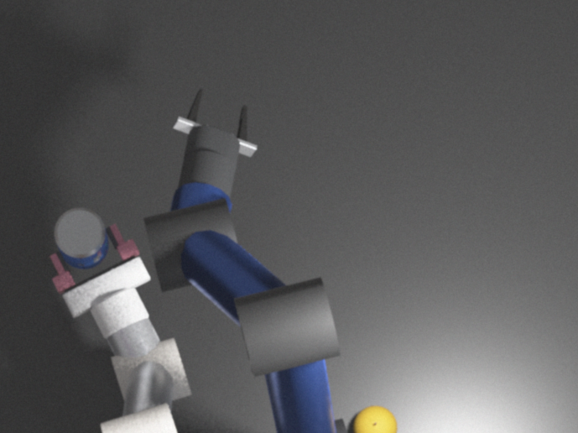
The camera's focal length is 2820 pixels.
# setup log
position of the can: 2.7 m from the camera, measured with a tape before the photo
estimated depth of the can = 2.7 m
